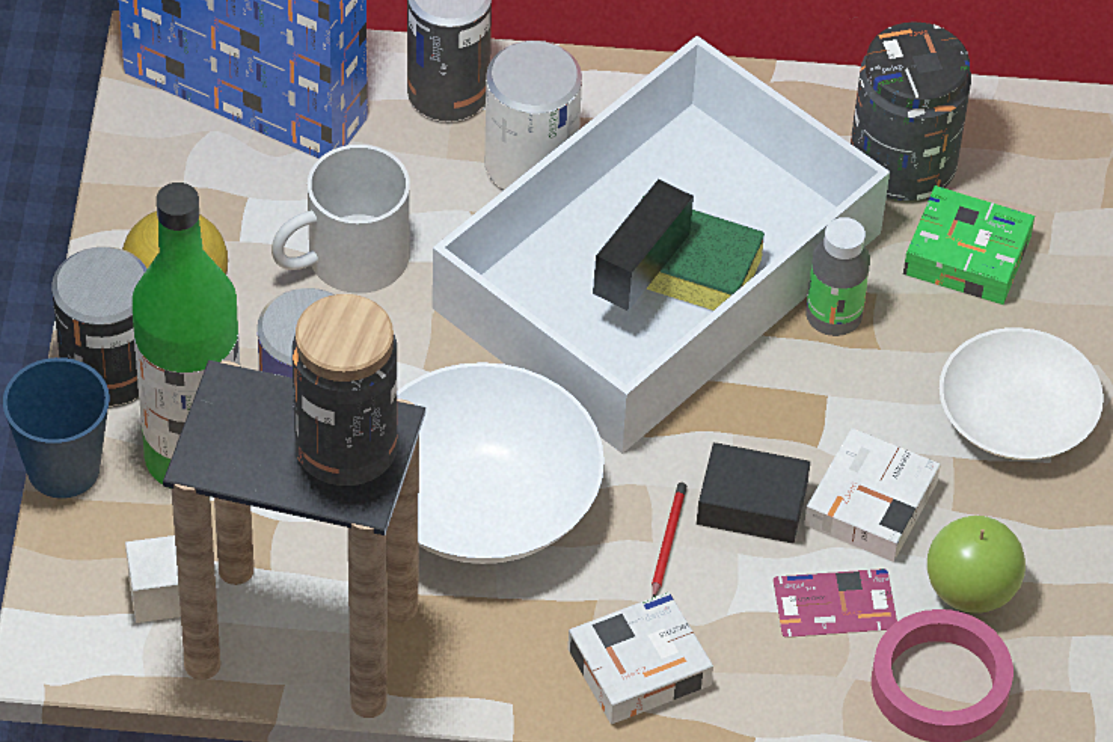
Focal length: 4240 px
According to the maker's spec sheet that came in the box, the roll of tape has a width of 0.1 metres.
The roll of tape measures 0.1 metres across.
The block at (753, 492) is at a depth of 3.17 metres.
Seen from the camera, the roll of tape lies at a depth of 3.12 metres.
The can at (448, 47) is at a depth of 3.34 metres.
